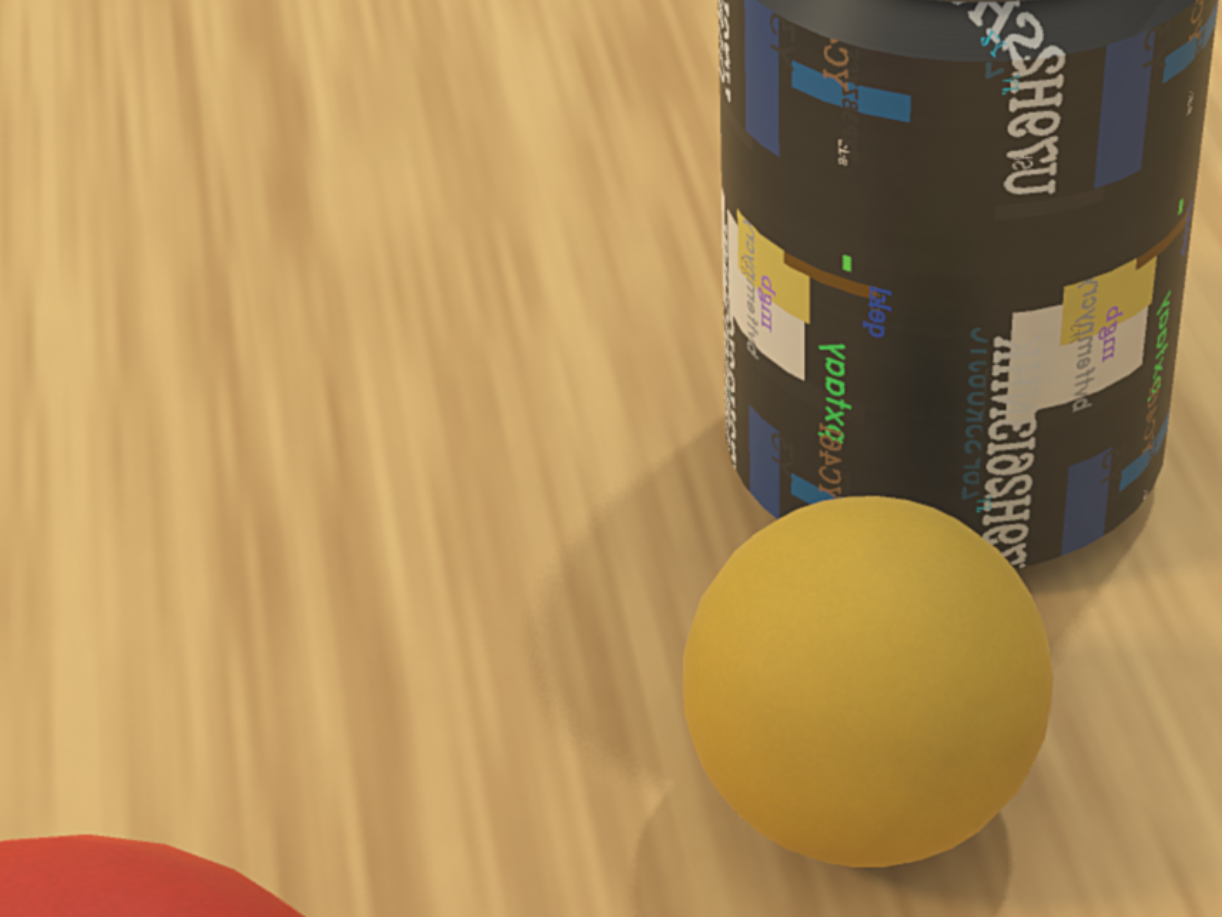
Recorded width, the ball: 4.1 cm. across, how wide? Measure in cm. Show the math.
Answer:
Physical size = 4.1 cm (your figure)
There's nothing to calculate: the width is 4.1 cm.
